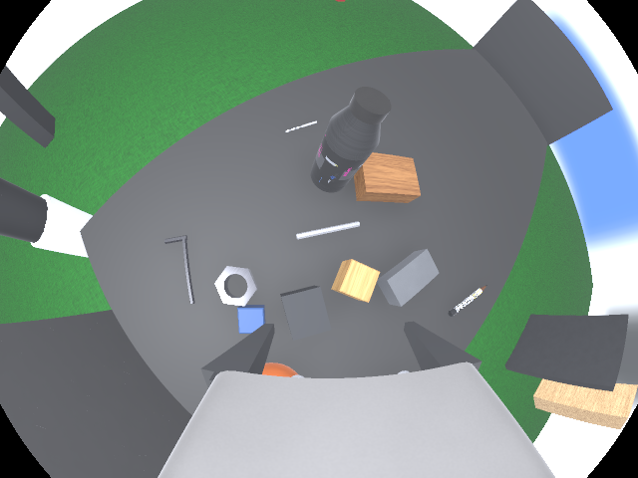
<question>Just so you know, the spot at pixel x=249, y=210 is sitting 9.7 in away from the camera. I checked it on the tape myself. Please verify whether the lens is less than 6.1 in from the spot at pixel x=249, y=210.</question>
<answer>no</answer>
